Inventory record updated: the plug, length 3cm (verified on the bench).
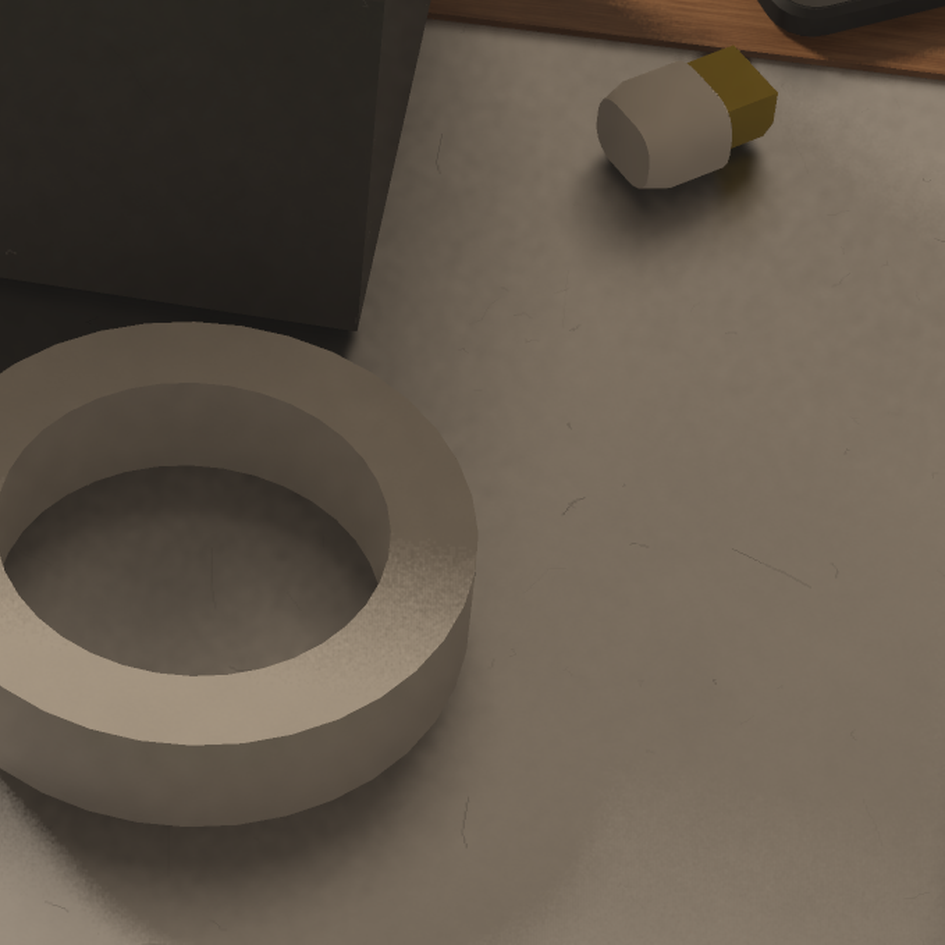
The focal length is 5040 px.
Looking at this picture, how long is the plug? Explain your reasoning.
Real size = 3.0 cm, as given
No estimate is needed, so the answer is 3.0 cm.
